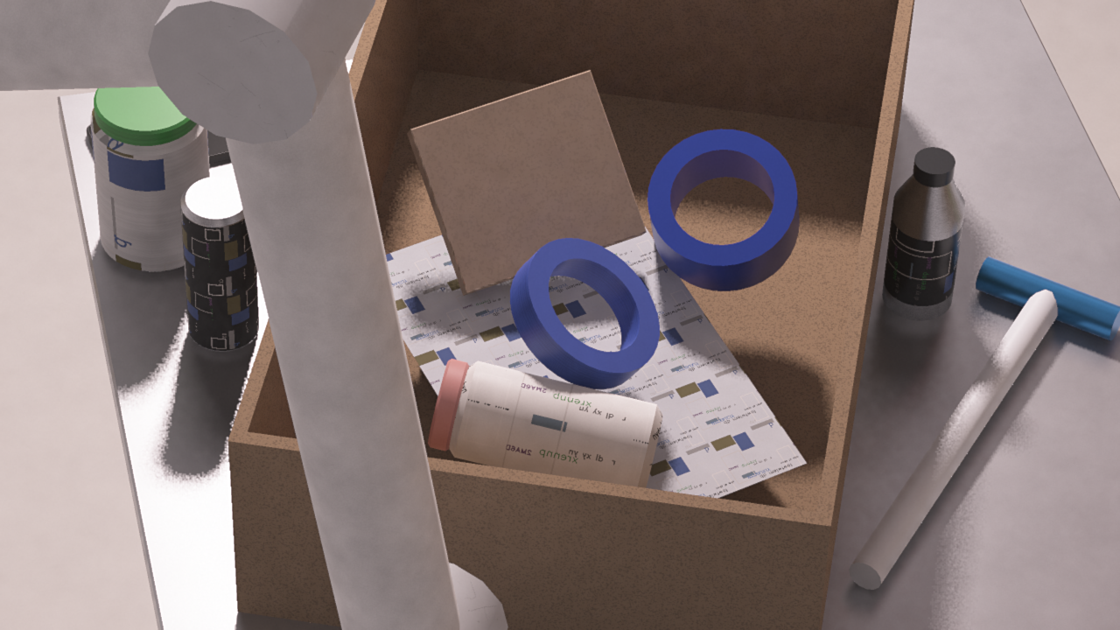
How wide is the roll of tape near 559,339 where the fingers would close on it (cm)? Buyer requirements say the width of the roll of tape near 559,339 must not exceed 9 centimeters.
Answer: 11 centimeters
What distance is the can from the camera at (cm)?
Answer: 262 centimeters
